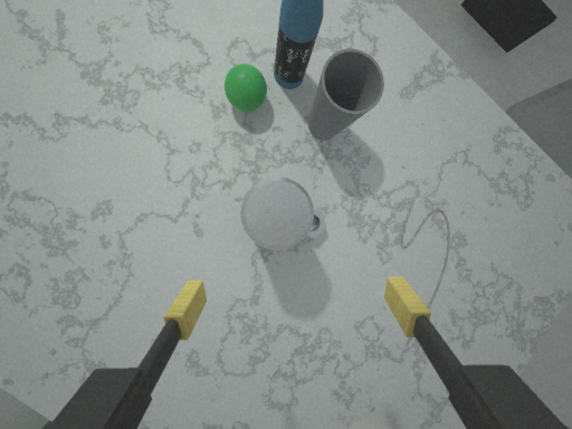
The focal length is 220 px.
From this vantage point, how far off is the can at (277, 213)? 7.6 in
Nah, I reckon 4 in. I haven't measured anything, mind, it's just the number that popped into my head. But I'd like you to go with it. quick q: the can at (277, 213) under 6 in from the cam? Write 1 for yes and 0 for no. 0
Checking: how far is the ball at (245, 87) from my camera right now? 10.3 in
